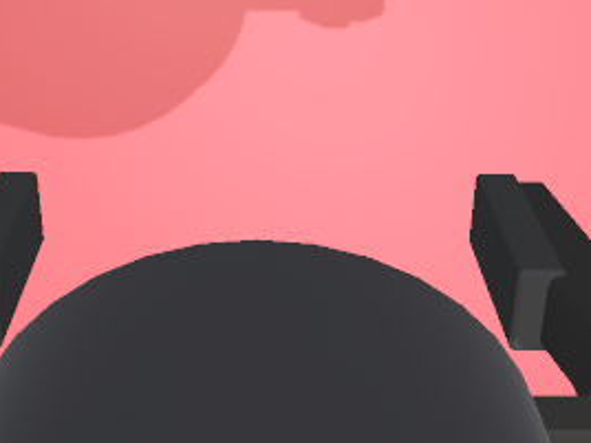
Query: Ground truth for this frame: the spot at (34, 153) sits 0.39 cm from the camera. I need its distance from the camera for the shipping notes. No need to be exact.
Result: I think there's been a mix-up: it looks like 22 cm, not 0.39 cm.
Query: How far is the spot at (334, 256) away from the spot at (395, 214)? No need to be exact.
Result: Approximately 15 cm.
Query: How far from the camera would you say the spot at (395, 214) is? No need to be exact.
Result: Estimated at 23 cm.
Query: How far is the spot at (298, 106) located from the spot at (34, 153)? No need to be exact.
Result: They're about 6 cm apart.
